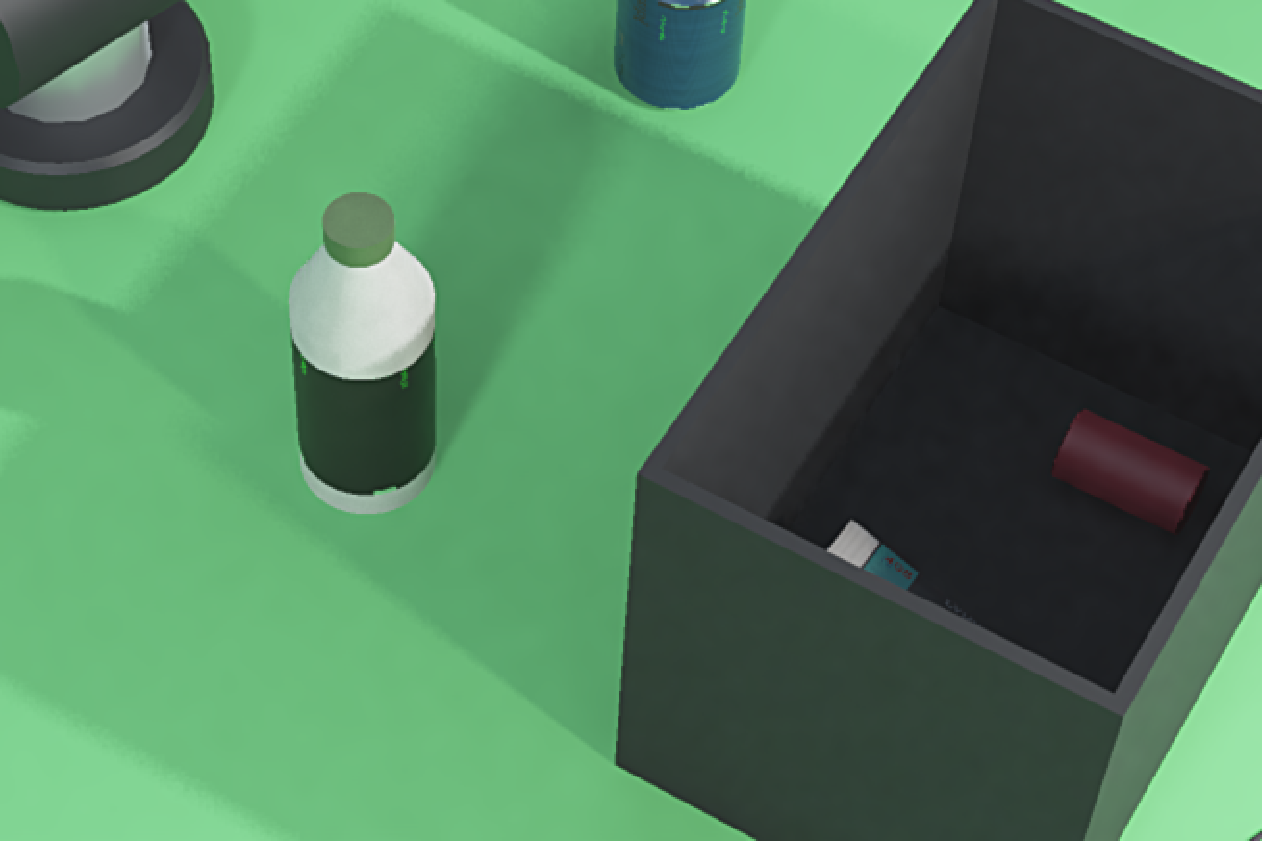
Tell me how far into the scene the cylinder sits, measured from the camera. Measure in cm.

145 centimeters.

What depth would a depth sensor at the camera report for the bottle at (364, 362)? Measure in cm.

138 centimeters.

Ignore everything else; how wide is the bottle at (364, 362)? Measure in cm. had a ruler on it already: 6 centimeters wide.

6 centimeters.

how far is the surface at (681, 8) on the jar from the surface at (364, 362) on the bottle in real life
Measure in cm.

28 centimeters.

